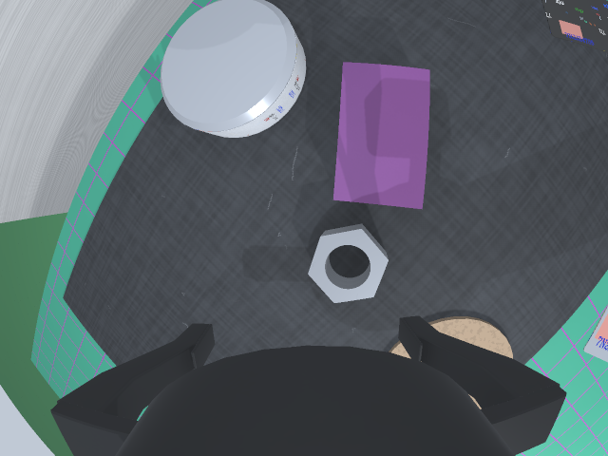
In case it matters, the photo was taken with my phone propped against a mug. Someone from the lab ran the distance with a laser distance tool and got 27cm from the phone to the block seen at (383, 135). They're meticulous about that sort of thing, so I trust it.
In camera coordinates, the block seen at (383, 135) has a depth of 27cm.
